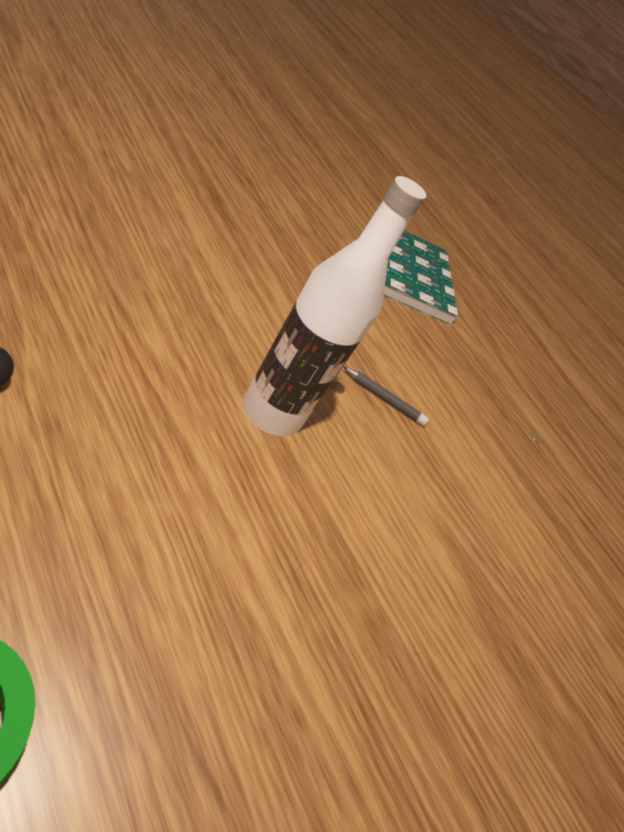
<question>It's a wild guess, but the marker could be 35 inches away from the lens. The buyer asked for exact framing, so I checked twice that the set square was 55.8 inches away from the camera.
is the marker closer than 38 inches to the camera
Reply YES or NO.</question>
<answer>YES</answer>
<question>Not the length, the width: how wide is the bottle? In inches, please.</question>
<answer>About 2.9 inches</answer>
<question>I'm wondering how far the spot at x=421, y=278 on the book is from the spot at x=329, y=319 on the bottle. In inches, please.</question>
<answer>About 20.2 inches</answer>
